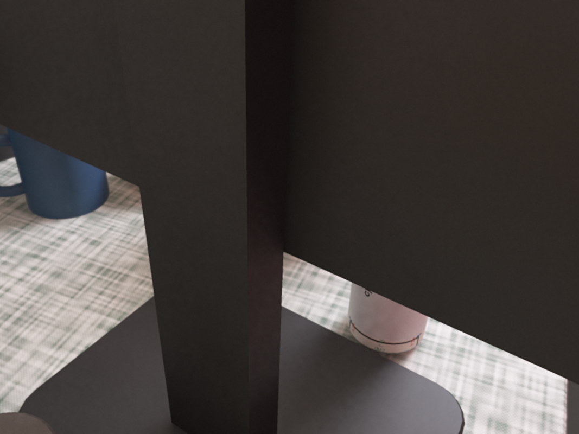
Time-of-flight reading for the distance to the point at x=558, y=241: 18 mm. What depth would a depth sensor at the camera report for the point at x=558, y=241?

18 mm can't be right. It looks like about 17.7cm.

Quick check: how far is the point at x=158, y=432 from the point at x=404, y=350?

My estimate is 16.3cm.

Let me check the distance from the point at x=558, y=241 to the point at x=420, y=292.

About 5.5cm apart.

